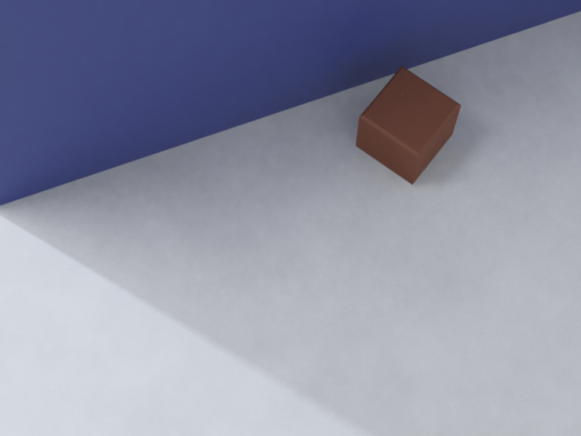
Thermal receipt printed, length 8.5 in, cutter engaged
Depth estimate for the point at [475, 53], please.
roughly 21.8 in

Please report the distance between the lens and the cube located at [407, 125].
roughly 19.8 in

